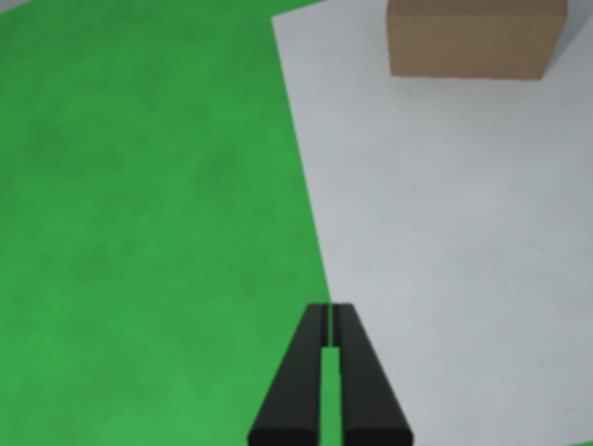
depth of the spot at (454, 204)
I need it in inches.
13.8 inches
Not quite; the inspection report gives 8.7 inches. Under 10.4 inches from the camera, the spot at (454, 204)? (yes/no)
Yes
